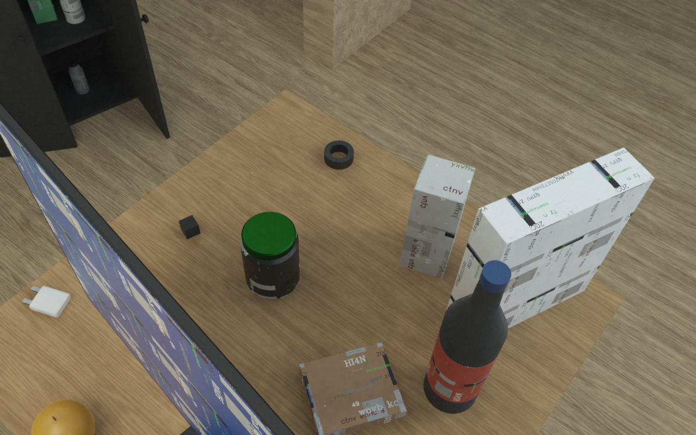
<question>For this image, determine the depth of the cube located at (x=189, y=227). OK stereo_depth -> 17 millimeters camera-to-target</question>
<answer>It looks closer to 1057 millimeters, so I'd double-check that 17 millimeters.</answer>
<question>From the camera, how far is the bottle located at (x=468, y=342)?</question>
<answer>763 millimeters.</answer>
